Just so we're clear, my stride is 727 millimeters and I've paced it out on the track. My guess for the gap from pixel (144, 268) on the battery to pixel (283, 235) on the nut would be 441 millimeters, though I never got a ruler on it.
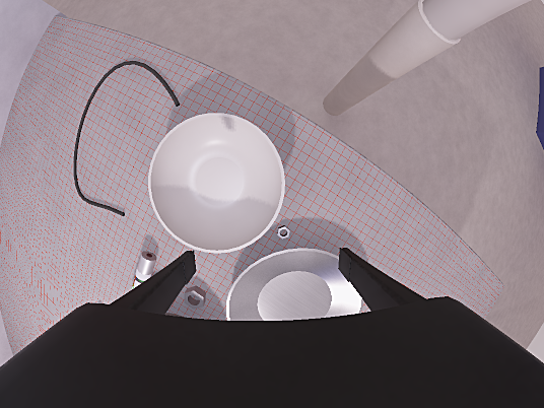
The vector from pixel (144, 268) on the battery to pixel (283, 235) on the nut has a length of 175 millimeters.
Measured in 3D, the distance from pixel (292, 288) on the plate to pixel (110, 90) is 352 millimeters.
